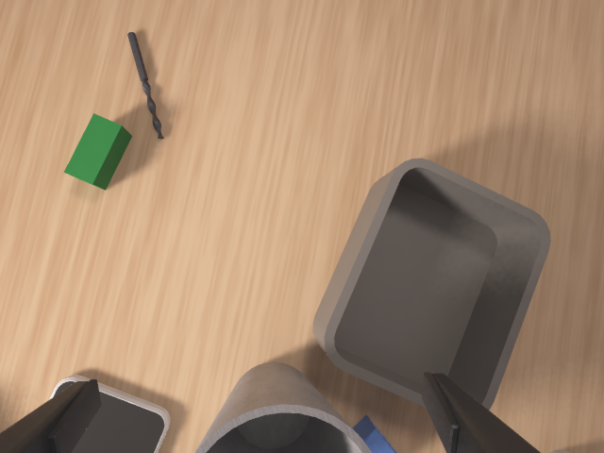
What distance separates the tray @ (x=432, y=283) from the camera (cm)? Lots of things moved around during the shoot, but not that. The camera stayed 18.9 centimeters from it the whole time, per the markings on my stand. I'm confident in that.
18.9 centimeters
